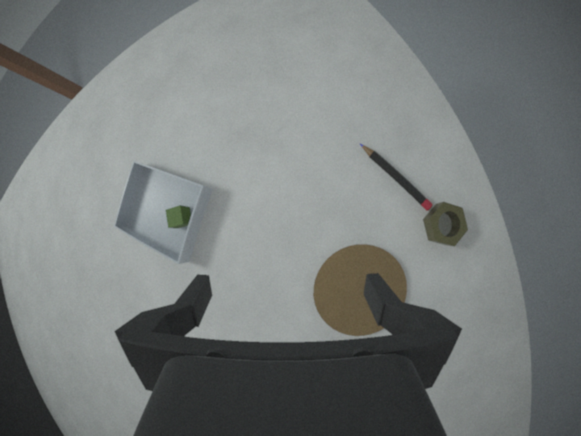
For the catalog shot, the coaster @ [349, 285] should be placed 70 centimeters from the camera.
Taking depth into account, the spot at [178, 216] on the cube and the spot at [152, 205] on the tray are 6 centimeters apart.
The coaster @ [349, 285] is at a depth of 24 centimeters.
